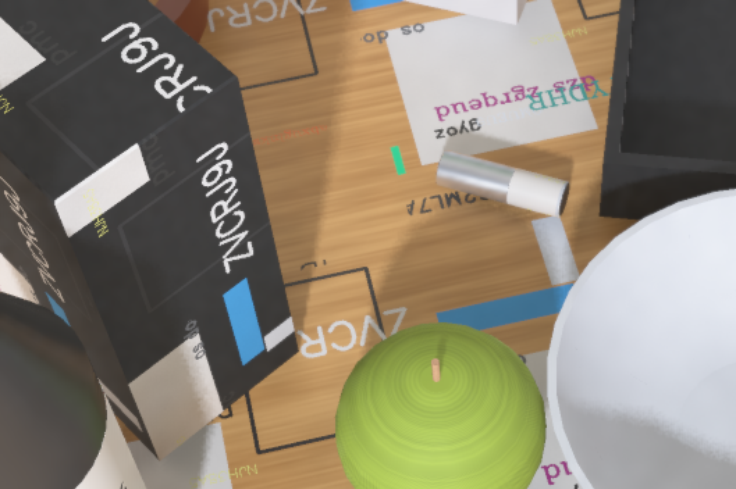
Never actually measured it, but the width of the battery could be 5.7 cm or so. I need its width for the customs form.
about 1.3 cm
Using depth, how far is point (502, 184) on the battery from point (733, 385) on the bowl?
about 11.8 cm
